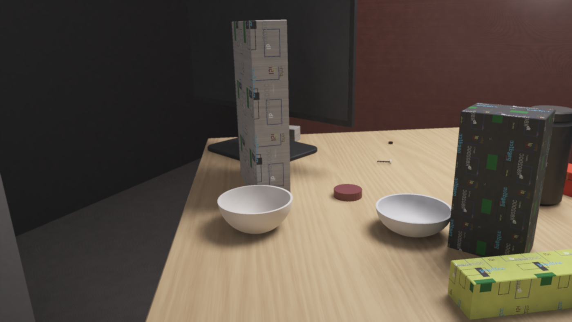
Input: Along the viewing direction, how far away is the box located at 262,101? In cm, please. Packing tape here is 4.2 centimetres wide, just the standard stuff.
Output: 62.9
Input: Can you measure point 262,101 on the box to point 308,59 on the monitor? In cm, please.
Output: 24.2
